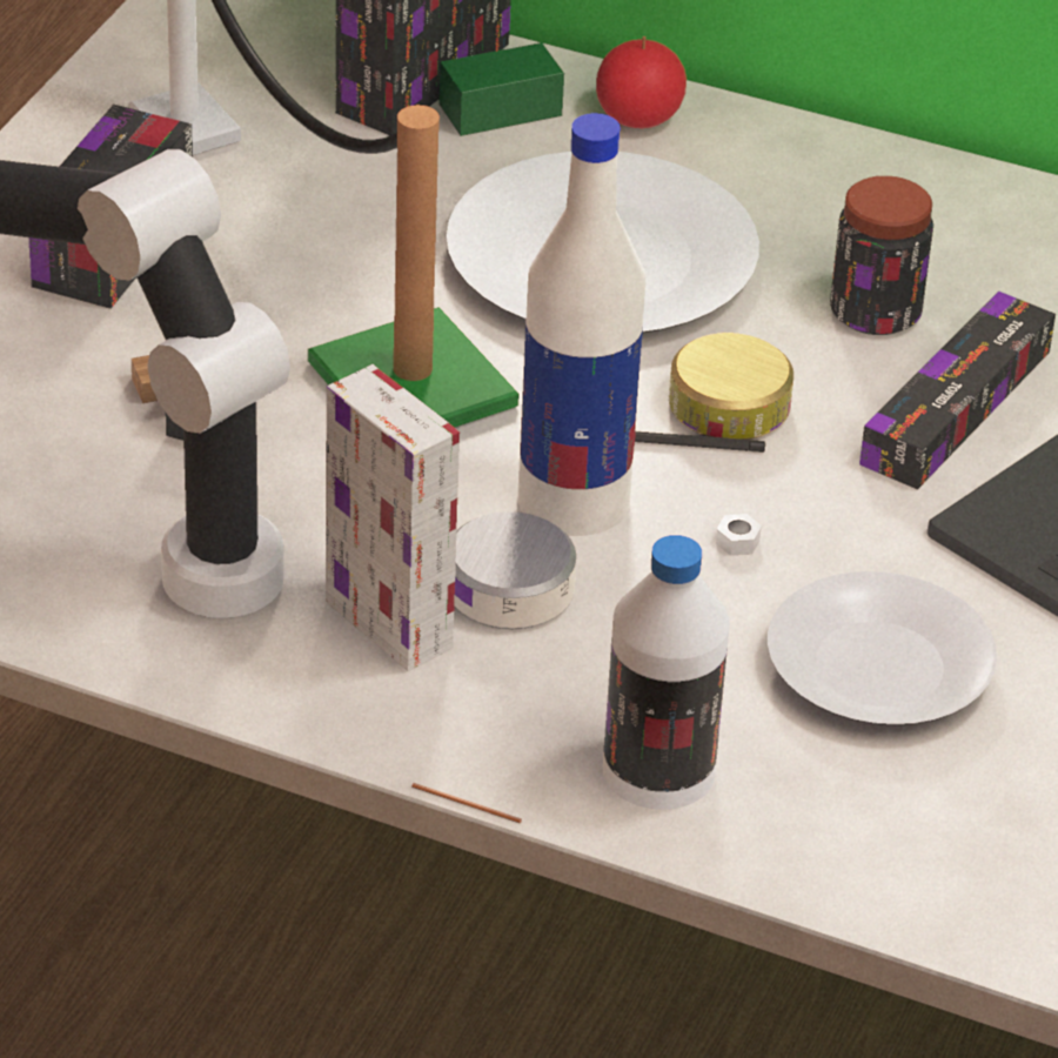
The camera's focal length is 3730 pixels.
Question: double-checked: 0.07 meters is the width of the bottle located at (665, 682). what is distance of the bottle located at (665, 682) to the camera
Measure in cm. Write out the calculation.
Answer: Actual span ≈ 7.0 cm (given)
Edge pixels: (609, 667), (725, 676)
Span in pixels = √((725 − 609)² + (676 − 667)²) = 116 px
Depth = focal length × actual span ÷ span in pixels = 3730 × 7.0 ÷ 116 = 225.1 cm
